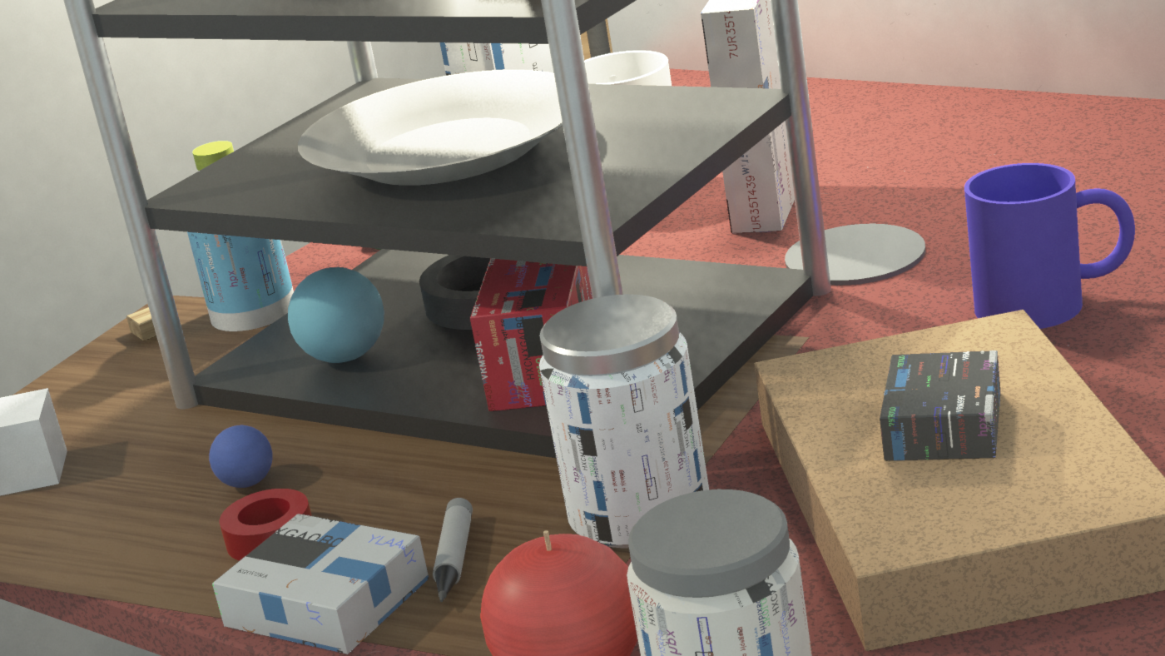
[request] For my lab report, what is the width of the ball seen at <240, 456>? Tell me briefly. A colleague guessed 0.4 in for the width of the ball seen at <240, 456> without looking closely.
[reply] That'd be about 1.5 in.
